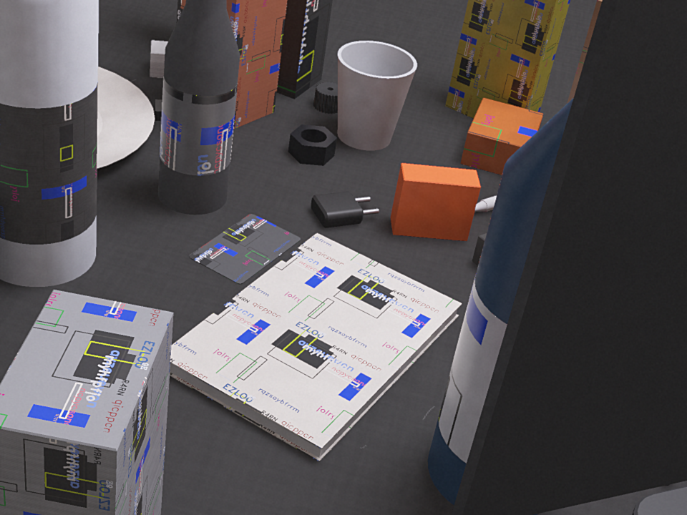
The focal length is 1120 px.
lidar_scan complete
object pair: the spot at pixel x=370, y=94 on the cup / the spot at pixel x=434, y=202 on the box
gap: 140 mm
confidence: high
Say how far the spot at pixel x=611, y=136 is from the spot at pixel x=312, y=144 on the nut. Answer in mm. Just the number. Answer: 625
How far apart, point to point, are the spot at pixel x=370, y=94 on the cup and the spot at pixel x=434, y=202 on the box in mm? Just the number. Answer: 140
